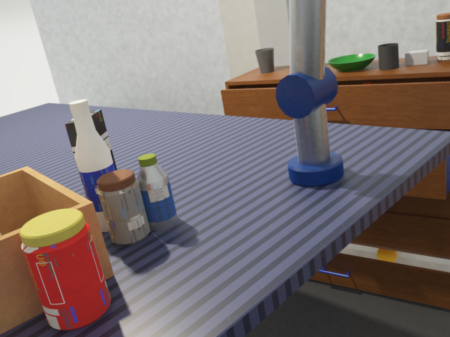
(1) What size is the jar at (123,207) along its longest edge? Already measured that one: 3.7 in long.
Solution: 3.7 in
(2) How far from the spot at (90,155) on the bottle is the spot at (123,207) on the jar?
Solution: Approx. 3.4 in
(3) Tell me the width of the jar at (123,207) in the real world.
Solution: Approx. 1.9 in
